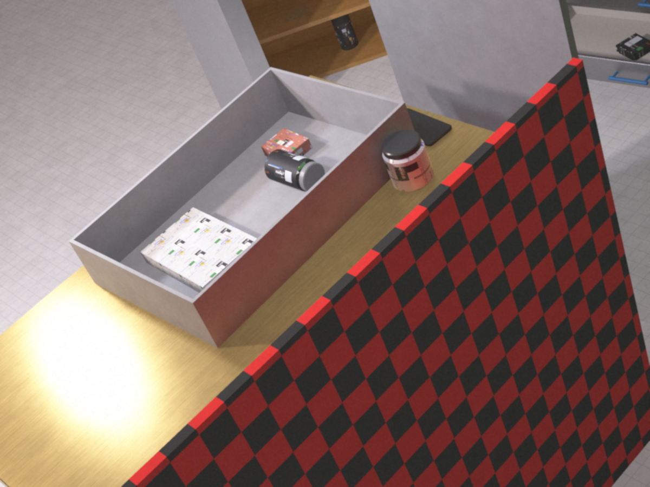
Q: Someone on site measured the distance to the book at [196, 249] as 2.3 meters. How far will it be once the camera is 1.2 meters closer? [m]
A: 1.1 meters
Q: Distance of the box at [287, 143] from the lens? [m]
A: about 2.47 meters
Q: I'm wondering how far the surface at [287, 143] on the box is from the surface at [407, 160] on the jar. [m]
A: about 0.35 meters
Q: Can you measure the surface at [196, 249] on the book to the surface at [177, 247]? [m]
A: about 0.05 meters
